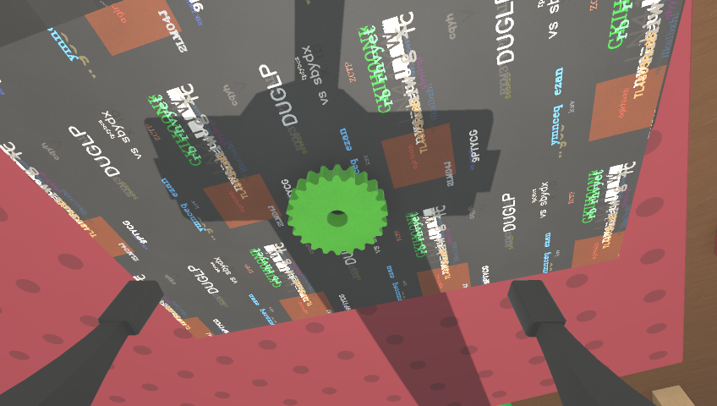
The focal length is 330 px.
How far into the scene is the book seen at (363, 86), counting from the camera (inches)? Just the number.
4.6
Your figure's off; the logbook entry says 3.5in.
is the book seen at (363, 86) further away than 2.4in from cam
Yes
